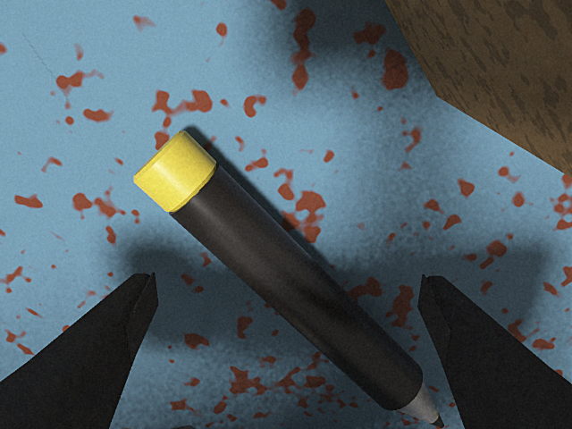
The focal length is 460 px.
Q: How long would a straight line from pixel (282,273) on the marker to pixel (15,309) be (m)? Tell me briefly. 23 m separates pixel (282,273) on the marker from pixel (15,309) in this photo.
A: That 23 m doesn't fit this picture. I'd estimate 0.09 m.
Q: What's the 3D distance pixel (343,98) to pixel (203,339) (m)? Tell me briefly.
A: Close to 0.088 m.
